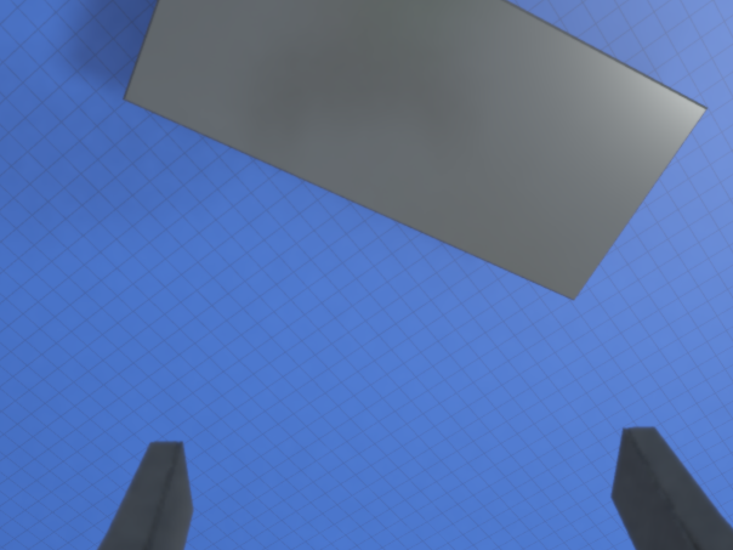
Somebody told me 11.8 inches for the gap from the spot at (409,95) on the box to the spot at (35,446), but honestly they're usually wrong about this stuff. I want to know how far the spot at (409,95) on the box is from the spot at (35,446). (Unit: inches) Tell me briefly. Looks like 9.4 inches.
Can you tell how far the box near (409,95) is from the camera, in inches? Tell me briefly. Maybe 8.9 inches.
